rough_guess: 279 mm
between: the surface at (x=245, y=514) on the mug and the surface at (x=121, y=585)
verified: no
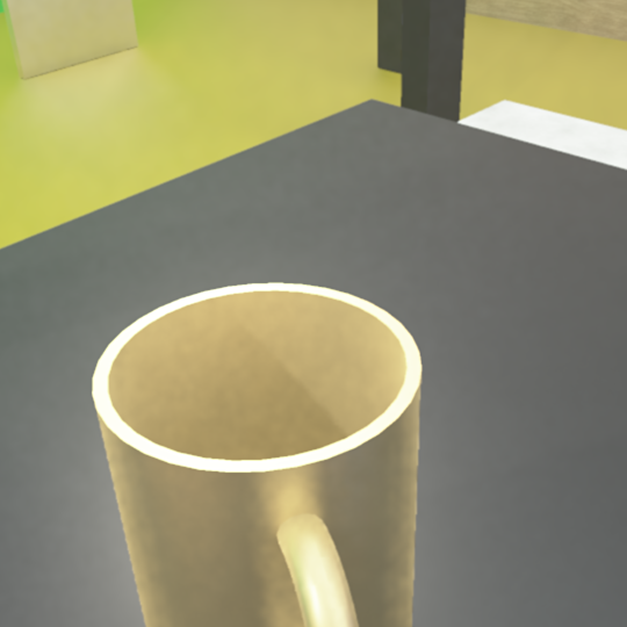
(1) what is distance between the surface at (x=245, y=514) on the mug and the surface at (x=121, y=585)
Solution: roughly 110 mm
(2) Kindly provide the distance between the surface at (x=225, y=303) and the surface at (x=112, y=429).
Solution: roughly 56 mm
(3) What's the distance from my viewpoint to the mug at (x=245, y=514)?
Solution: roughly 181 mm
